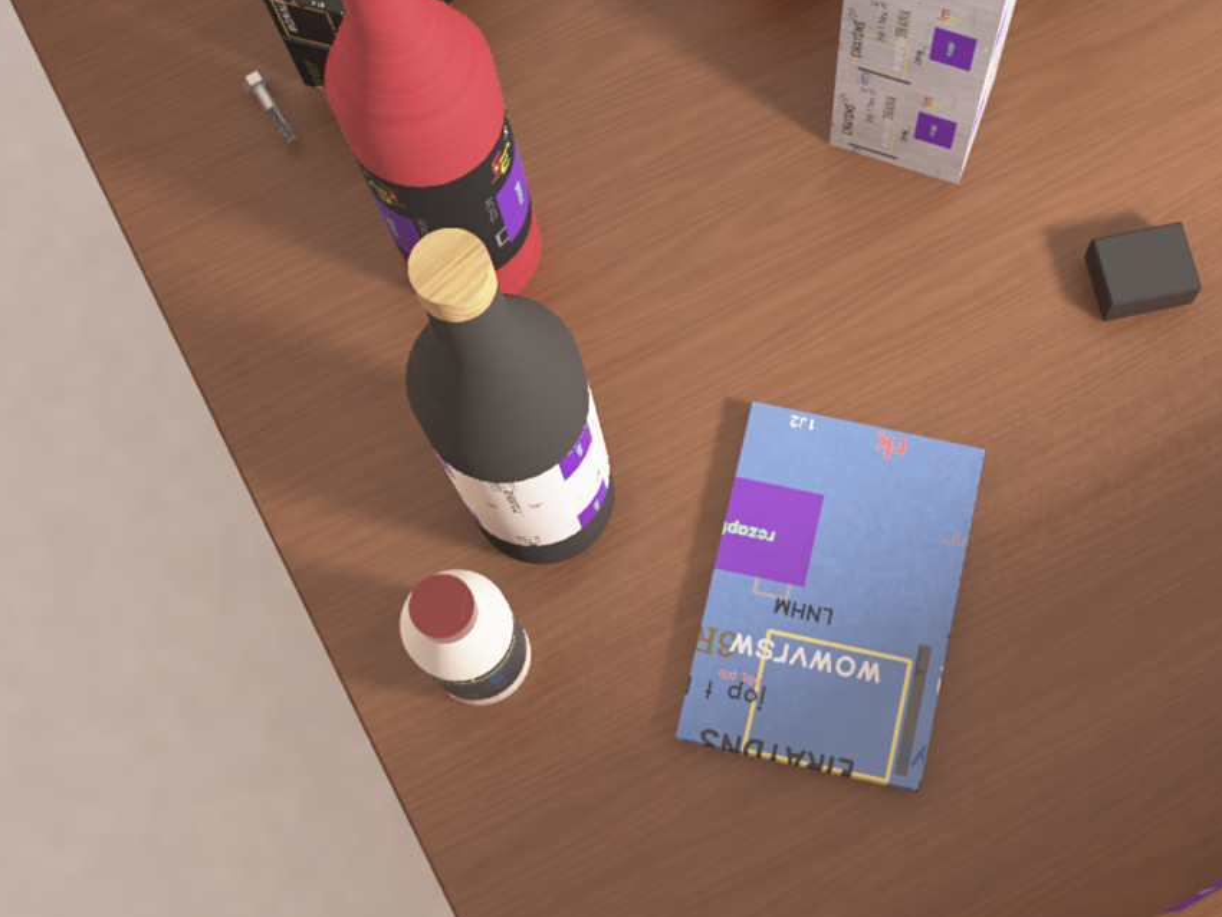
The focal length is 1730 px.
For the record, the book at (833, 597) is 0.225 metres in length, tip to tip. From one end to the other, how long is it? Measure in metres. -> 0.225 metres.
